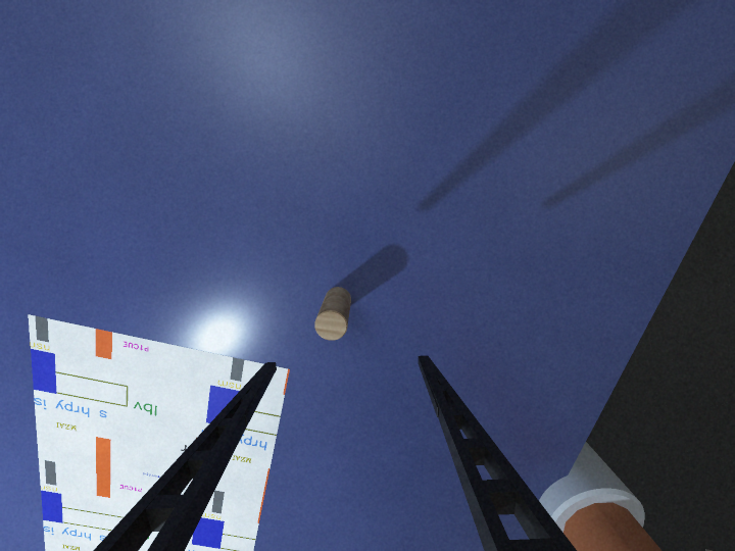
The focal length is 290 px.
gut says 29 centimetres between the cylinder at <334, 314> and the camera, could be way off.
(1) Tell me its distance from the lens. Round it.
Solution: 18 centimetres from the camera.
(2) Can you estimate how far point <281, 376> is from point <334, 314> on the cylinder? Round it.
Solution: roughly 11 centimetres
